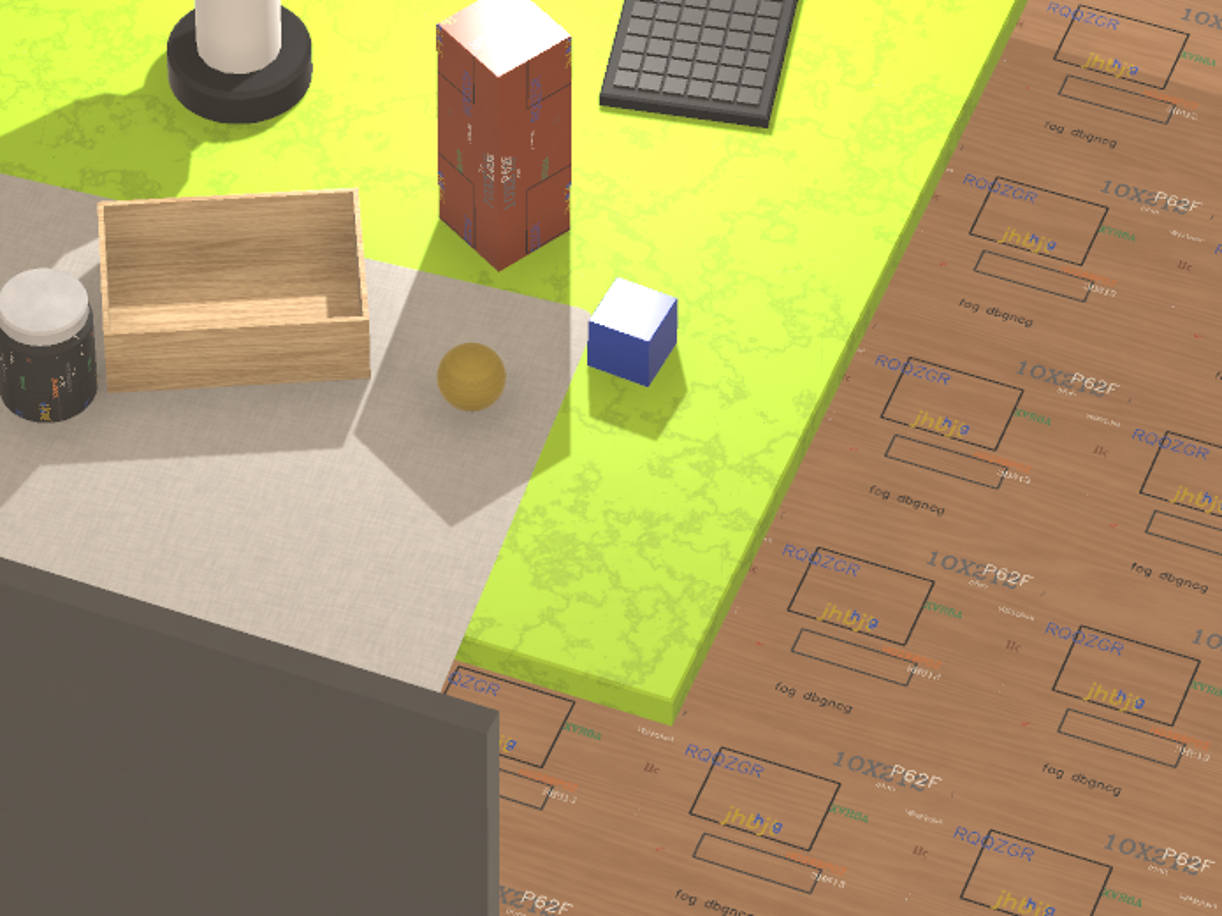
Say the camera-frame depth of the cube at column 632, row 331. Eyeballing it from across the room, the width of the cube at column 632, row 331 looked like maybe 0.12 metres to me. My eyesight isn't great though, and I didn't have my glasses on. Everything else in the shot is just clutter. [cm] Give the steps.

Actual size ≈ 6.6 cm
Opposite edges: (591, 317), (672, 346)
Size in pixels = √((672 - 591)² + (346 - 317)²) = 86 px
Focal length ≈ 6590 px
Depth = focal length × actual size / size in pixels = 6590 × 6.6 / 86 = 505.7 cm
